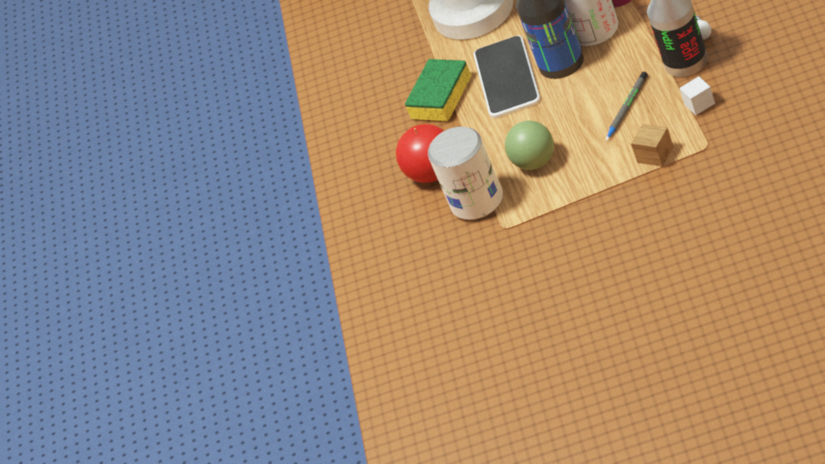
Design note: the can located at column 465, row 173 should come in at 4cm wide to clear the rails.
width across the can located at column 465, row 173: 7cm.
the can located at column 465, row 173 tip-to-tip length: 13cm.
